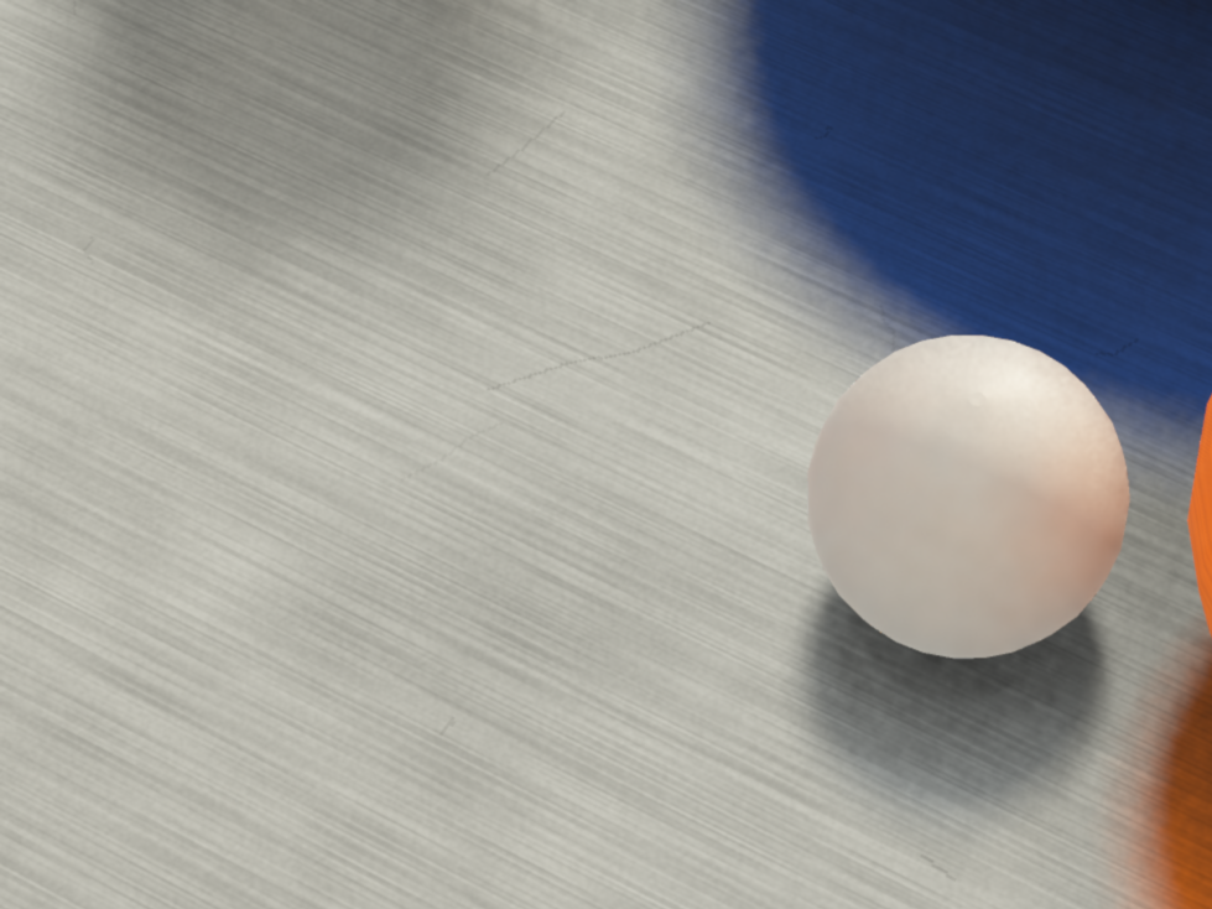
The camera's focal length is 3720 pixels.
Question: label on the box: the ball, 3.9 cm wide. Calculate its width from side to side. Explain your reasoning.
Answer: True size ≈ 3.9 cm, as given
Answer: 3.9 cm
